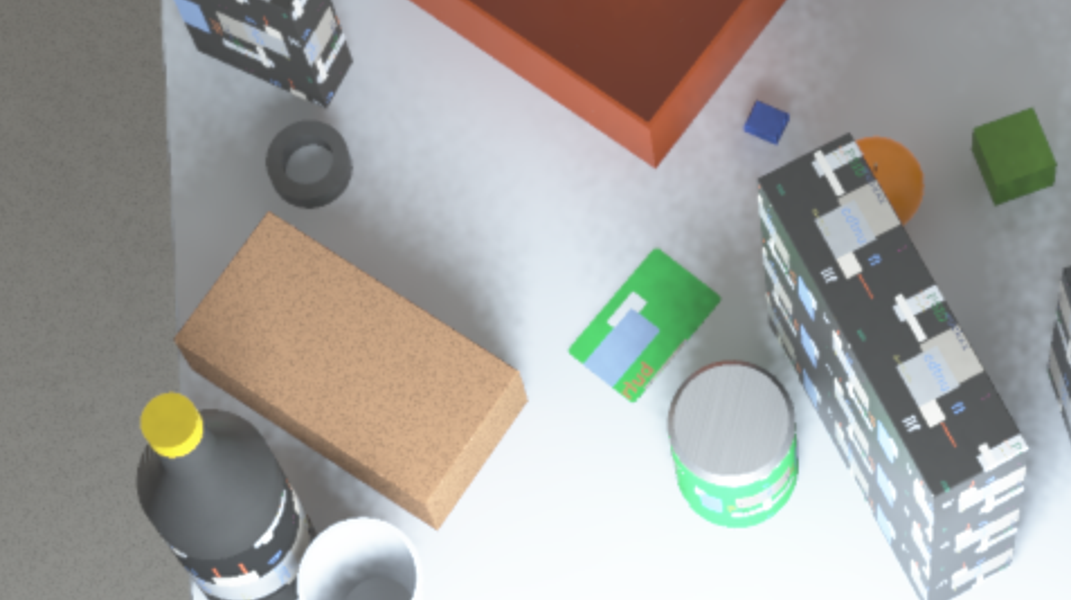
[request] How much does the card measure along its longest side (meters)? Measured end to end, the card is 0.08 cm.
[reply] I think there's been a mix-up: it looks like 0.08 meters, not 0.08 cm.
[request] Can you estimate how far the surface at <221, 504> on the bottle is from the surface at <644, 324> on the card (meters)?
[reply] 0.34 meters
